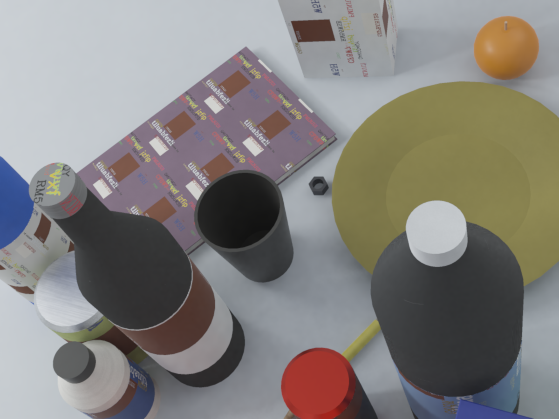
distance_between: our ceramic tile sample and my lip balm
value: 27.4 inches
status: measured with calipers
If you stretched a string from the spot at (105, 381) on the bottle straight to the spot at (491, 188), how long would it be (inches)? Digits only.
14.9
